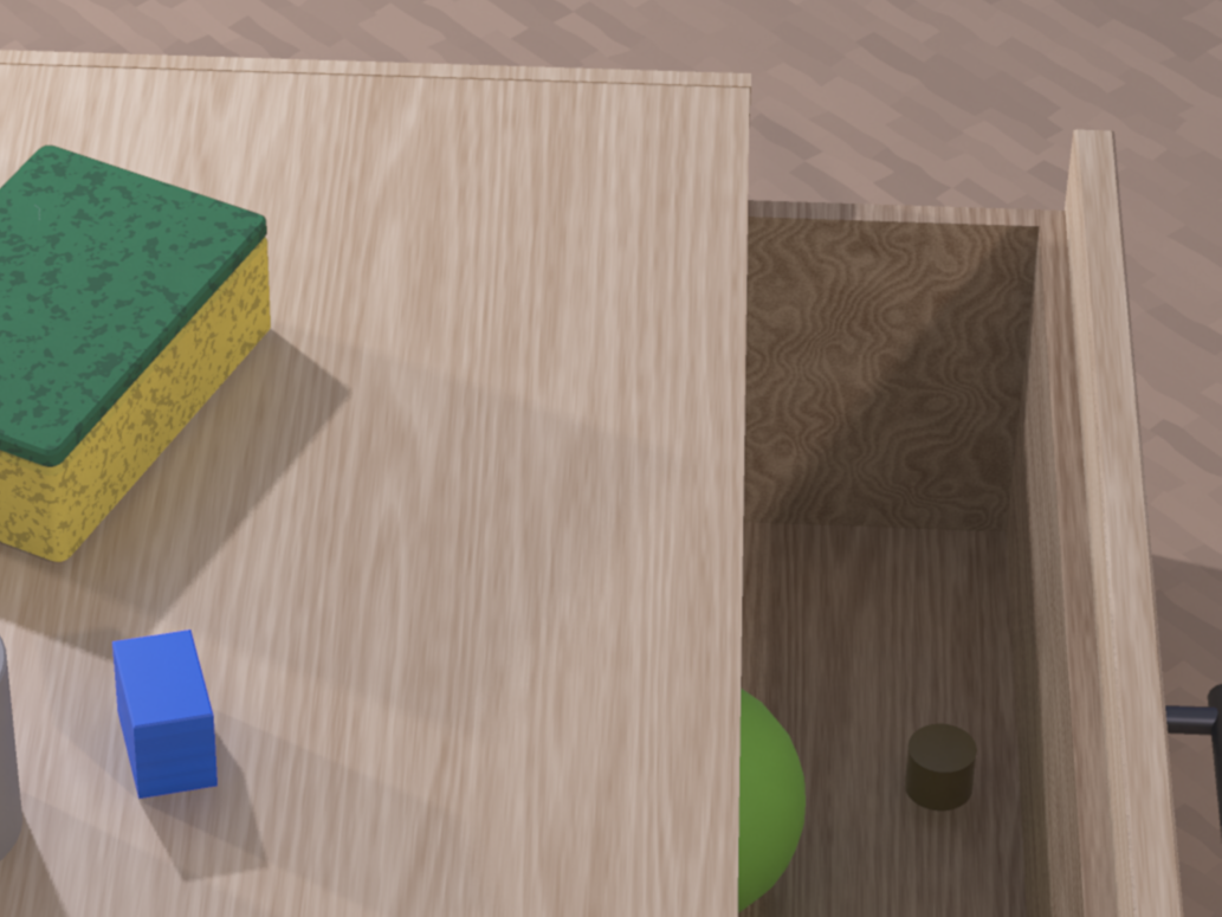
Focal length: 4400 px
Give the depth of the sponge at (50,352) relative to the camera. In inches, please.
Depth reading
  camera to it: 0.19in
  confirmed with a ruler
It looks closer to 45.3in, so I'd double-check that 0.19in.
